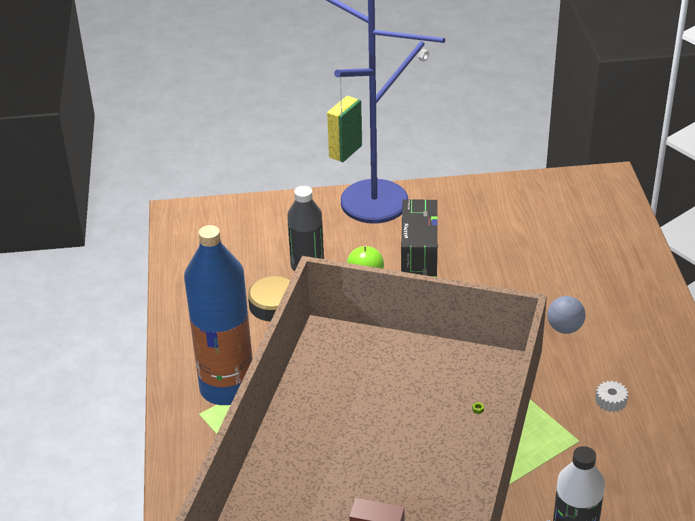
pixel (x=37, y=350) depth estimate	3.5 meters
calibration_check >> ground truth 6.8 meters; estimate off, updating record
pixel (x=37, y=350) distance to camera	6.8 meters
